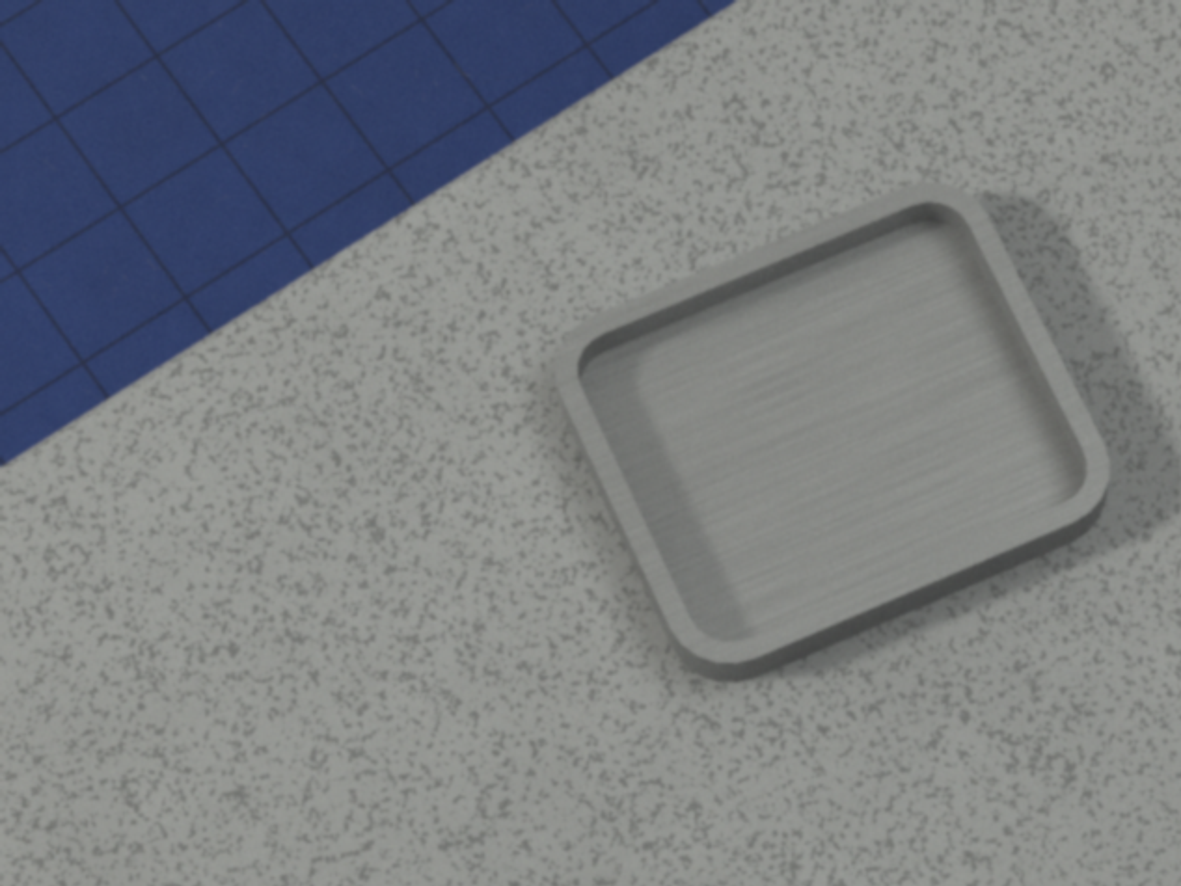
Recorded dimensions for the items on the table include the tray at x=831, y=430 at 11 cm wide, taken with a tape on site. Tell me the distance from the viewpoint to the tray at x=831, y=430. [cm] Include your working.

Physical span = 11.0 cm, as given
Opposite edges: (615, 522), (1048, 336)
Apparent span = √((1048 - 615)² + (522 - 336)²) = 471 px
Focal length ≈ 4930 px
Distance from the camera = focal length × physical span / apparent span = 4930 × 11.0 / 471 = 115.1 cm
